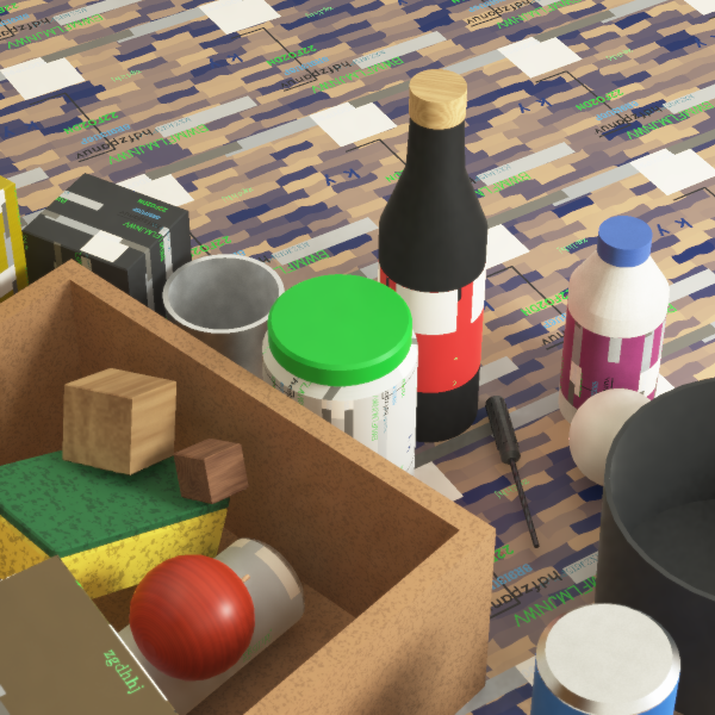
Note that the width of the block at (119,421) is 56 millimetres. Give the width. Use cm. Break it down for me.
Physical size = 5.6 cm (from the question)
There's nothing to calculate: the width is 5.6 cm.
